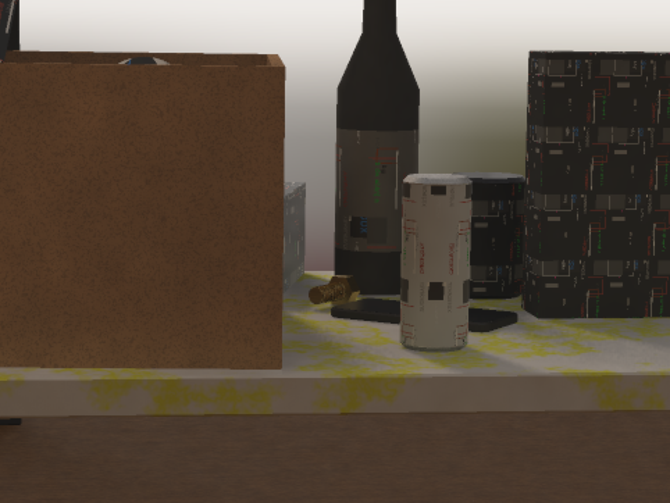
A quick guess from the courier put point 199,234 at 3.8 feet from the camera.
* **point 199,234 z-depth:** 4.8 feet
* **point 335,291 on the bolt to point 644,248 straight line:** 0.9 feet
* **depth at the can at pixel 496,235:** 6 feet
